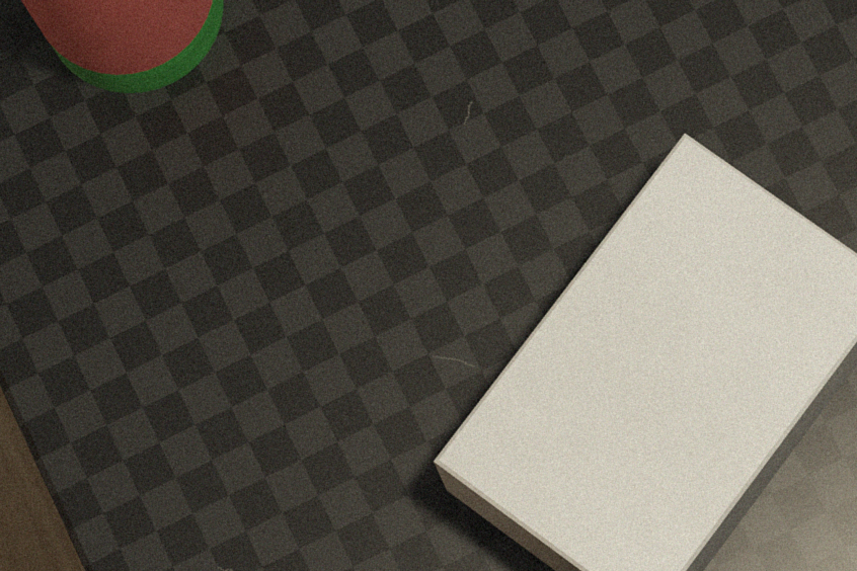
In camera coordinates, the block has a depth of 66.3 centimetres.
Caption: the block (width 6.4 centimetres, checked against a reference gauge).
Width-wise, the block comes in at 6.4 centimetres.
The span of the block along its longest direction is 9.8 centimetres.
